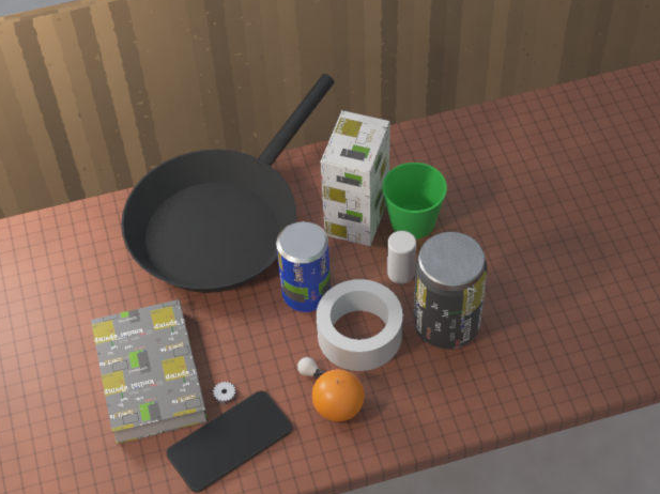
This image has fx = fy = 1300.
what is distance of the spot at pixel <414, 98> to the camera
8 ft

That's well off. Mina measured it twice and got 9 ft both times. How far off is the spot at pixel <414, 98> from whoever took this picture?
9 ft

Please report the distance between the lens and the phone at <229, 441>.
6 ft

